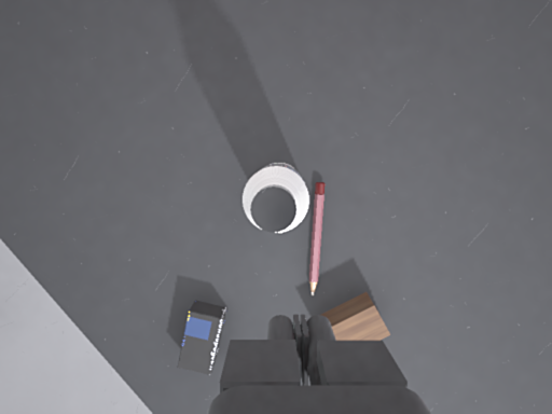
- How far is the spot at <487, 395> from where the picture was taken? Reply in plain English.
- It's 370 millimeters away.
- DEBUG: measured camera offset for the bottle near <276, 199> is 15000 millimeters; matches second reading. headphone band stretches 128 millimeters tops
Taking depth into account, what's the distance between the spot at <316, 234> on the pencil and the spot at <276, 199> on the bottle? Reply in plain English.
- Estimated: 139 millimeters.
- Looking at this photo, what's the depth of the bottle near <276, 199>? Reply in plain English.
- I think there's been a mix-up: it looks like 206 millimeters, not 15000 millimeters.
